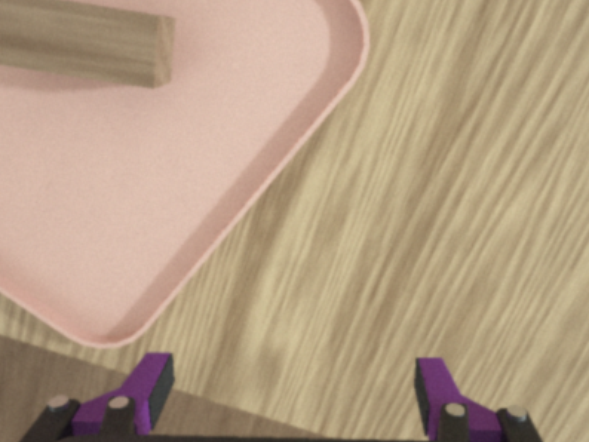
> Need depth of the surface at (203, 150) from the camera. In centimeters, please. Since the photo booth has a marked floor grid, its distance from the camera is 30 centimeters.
30 centimeters
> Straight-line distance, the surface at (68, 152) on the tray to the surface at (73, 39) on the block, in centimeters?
about 6.8 centimeters
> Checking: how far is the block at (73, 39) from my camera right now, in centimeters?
about 25.5 centimeters
